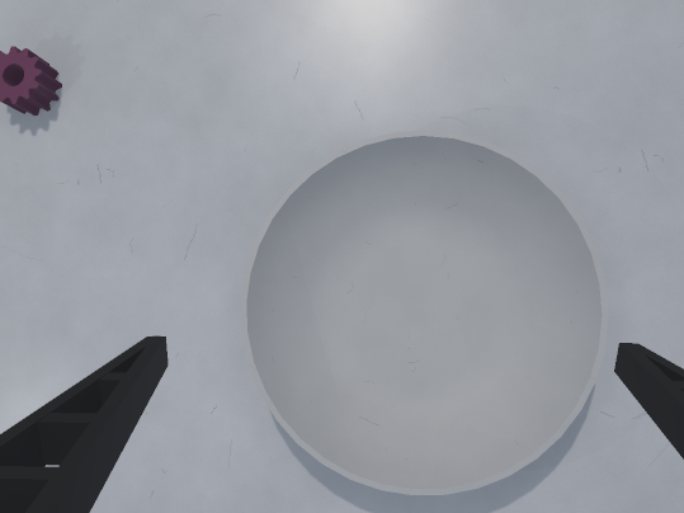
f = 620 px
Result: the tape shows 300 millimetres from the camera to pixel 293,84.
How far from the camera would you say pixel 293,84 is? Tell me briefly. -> 300 millimetres.
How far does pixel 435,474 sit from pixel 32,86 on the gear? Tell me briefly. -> I get 255 millimetres.
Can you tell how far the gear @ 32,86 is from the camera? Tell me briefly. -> That's 296 millimetres.
